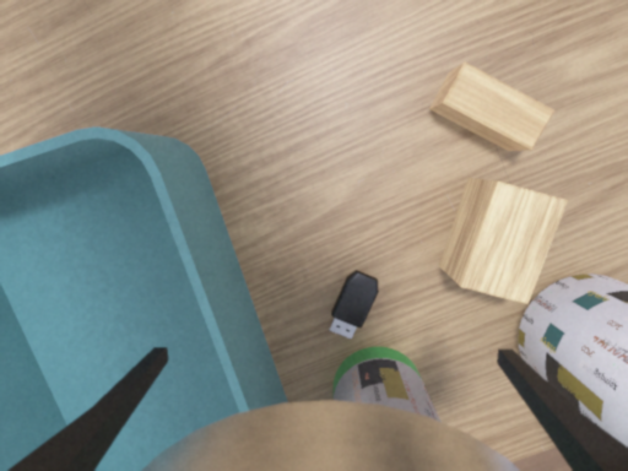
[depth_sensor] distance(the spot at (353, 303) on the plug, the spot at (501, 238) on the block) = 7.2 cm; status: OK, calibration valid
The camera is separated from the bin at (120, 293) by 20.2 cm.
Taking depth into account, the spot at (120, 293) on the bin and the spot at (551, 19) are 23.7 cm apart.
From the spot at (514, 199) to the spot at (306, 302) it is 10.6 cm.
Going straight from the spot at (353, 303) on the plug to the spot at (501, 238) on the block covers 7.2 cm.
